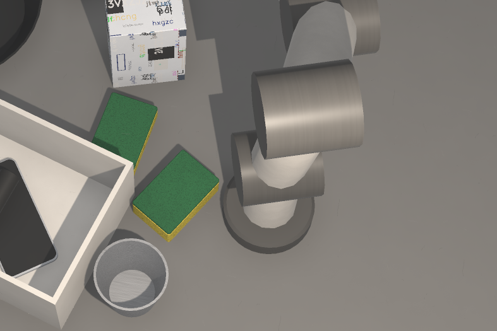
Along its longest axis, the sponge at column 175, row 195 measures 0.1m.
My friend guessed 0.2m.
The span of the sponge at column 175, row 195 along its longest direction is 0.1m.
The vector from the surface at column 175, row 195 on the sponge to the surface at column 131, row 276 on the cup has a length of 0.1m.
